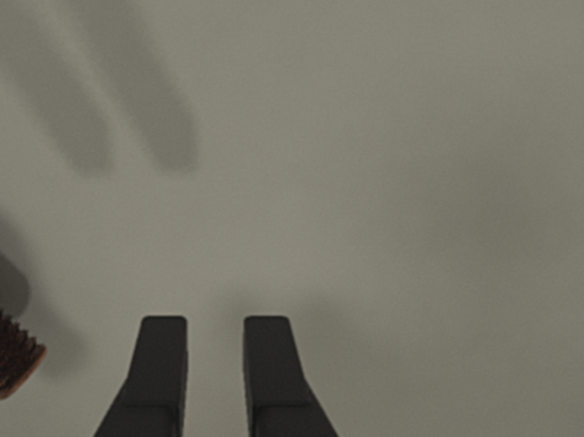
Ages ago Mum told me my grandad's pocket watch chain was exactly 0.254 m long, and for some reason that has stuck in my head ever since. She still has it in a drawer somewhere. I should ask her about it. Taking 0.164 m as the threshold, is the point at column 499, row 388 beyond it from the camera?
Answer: Yes.
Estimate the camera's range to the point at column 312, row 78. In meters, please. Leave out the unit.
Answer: 0.164
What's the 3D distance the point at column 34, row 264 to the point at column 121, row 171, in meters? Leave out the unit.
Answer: 0.034
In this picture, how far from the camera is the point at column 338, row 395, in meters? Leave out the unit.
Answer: 0.189
